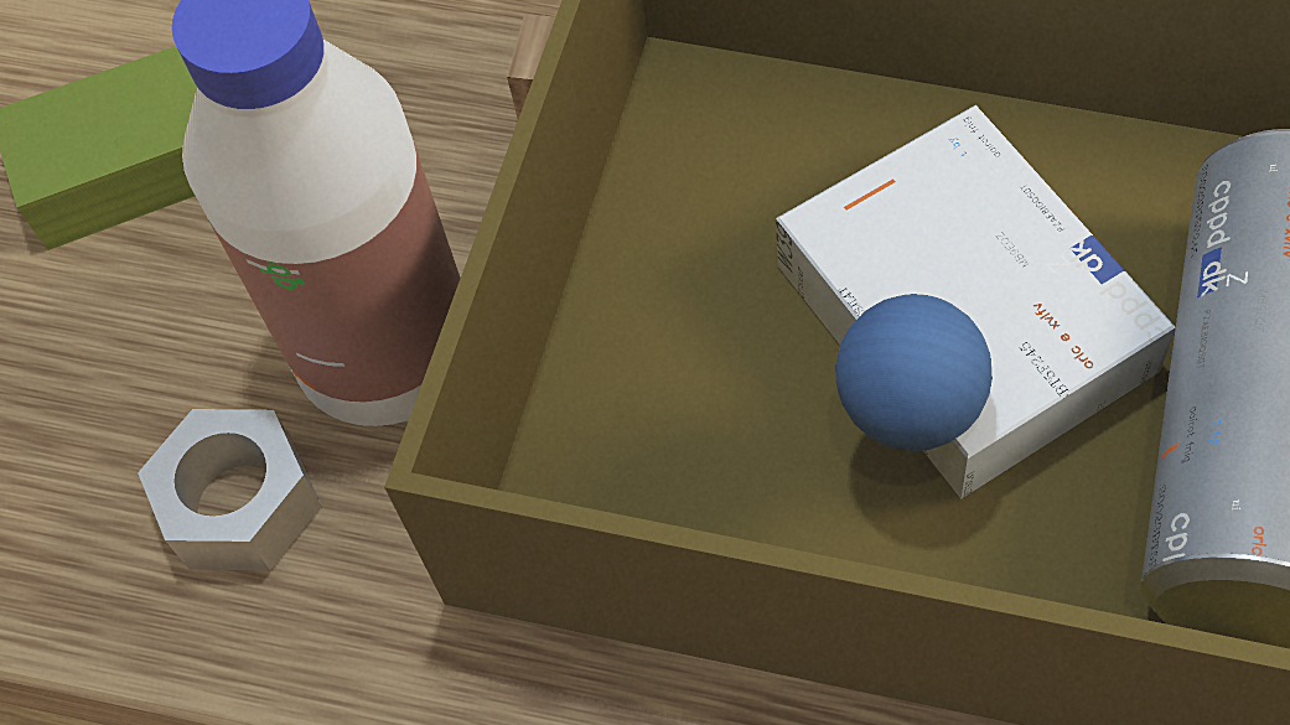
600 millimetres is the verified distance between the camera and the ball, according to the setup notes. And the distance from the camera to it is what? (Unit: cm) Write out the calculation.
Distance from the camera = 60.0 cm (your figure)
So the depth is 60.0 cm.
